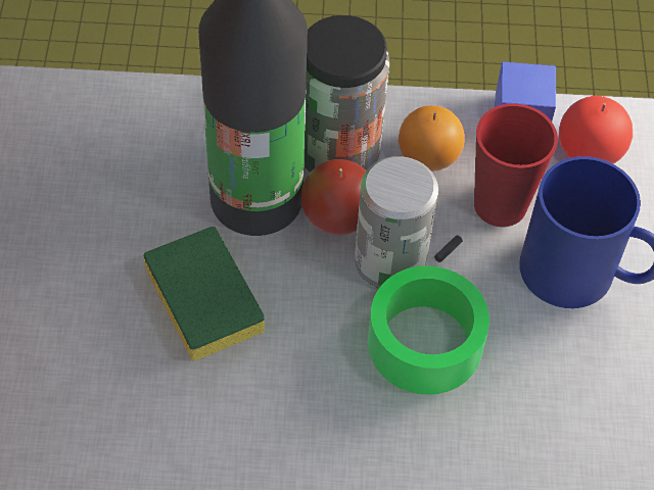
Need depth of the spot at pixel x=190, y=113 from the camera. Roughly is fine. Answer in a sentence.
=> The spot at pixel x=190, y=113 is at a depth of 135 centimeters.
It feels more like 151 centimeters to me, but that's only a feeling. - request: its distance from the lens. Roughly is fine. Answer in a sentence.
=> The camera depth at the spot at pixel x=190, y=113 is 135 centimeters.
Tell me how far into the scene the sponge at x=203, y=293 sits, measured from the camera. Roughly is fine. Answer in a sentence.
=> The sponge at x=203, y=293 has a depth from the camera of 120 centimeters.
